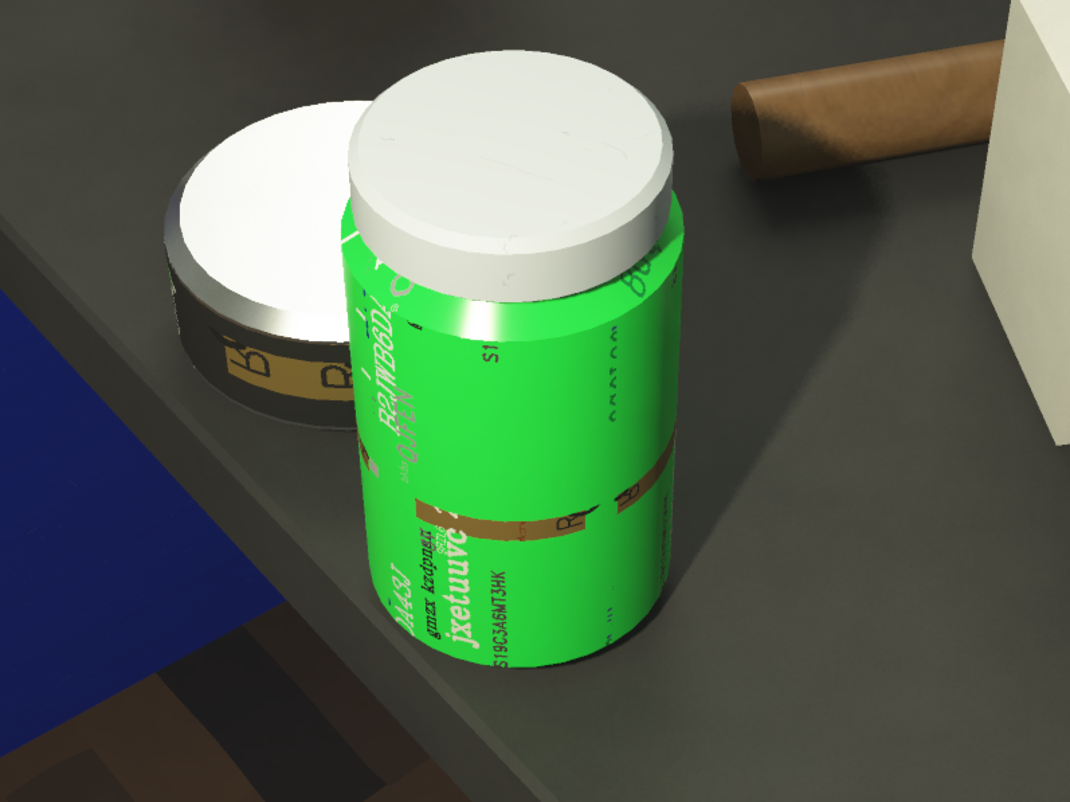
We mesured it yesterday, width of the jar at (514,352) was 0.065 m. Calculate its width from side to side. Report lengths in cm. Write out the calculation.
Physical span ≈ 6.5 cm (from the question)
There's nothing to calculate: the width is 6.5 cm.
